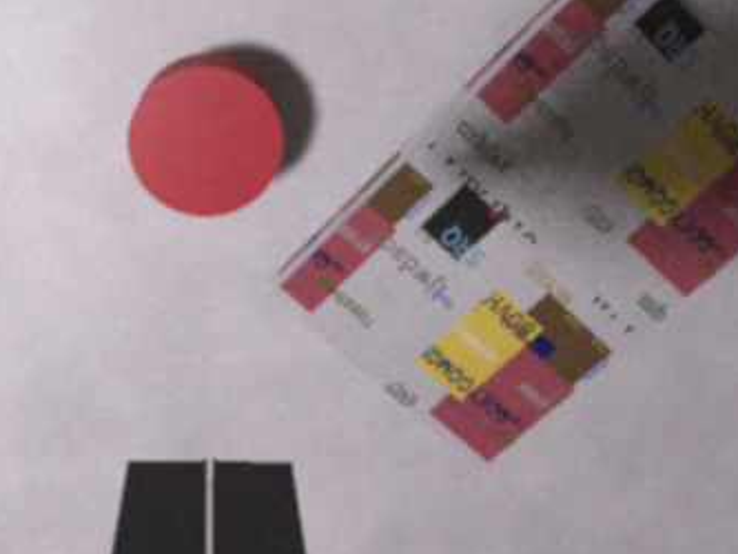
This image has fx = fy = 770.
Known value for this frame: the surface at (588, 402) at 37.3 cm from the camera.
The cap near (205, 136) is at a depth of 26.2 cm.
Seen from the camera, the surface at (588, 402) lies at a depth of 37.3 cm.
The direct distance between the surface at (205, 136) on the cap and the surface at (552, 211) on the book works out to 13.8 cm.
